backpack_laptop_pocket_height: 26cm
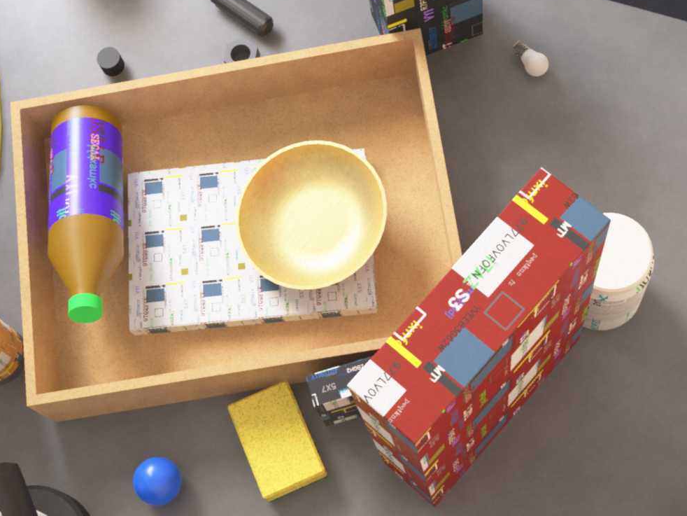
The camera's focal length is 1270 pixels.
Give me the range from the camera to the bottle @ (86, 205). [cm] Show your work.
Real size: about 6.6 cm
Edge pixels: (49, 214), (122, 214)
Size in the image = 122 - 49 = 73 px
Distance = focal length * real size / size in the image = 1270 * 6.6 / 73 = 114.8 cm
